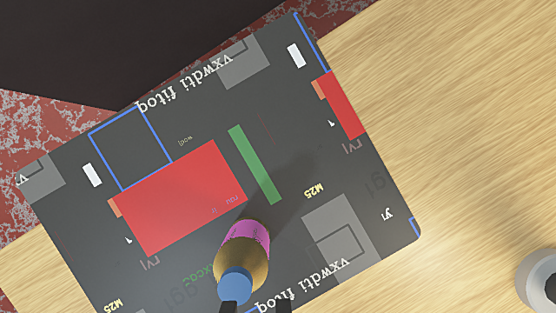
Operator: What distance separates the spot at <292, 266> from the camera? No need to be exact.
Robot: About 0.4 m.
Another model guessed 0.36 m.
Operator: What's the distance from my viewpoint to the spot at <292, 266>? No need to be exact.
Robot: About 0.4 m.
